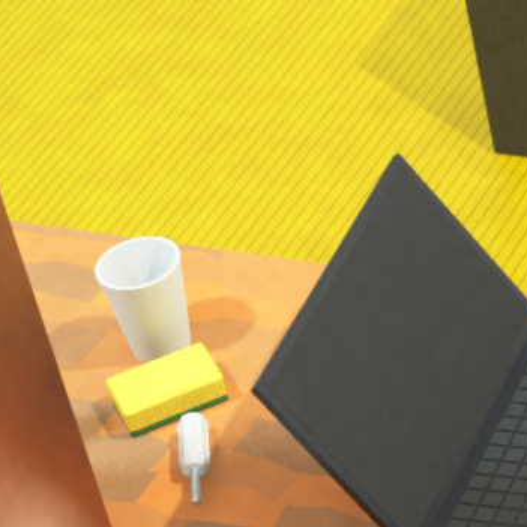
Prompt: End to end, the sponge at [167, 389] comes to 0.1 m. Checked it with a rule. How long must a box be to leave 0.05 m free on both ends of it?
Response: 0.2 m

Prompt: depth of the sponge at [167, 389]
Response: around 2.63 m

